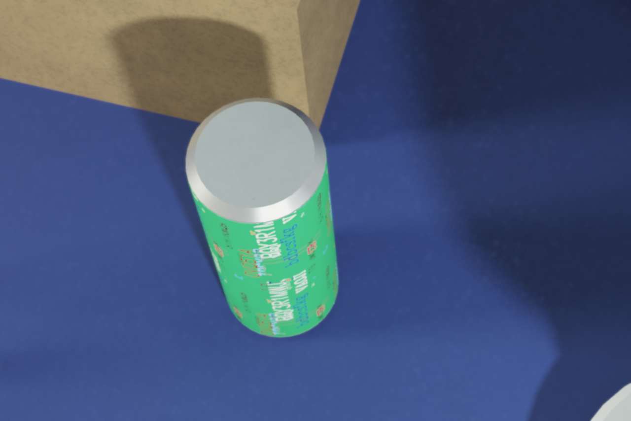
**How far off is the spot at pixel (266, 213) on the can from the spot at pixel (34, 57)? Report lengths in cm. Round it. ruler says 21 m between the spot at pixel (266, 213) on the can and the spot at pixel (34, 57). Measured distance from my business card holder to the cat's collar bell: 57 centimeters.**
Roughly 21 centimeters. The 21 m figure must have the wrong number or unit.

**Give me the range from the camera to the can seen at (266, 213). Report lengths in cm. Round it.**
About 46 centimeters.

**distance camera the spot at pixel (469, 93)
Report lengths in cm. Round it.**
About 63 centimeters.

